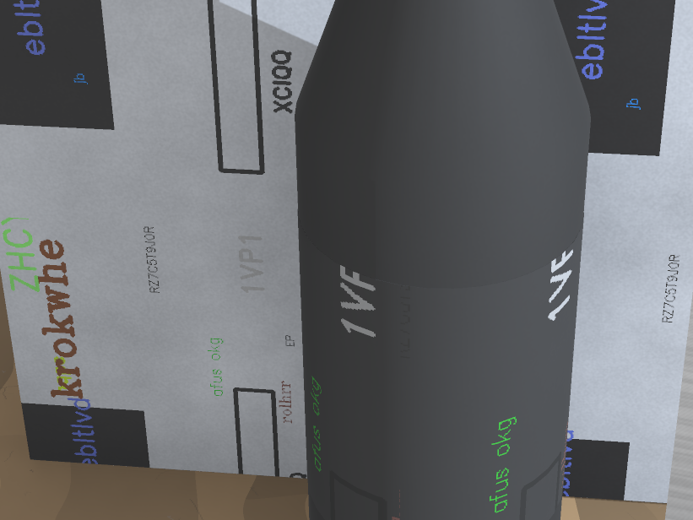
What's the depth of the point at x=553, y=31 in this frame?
About 32.5cm.
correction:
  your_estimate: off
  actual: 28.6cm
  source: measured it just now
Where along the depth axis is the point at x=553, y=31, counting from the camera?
28.6cm.
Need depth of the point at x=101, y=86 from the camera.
About 34.7cm.
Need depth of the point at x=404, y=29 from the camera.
About 27.6cm.
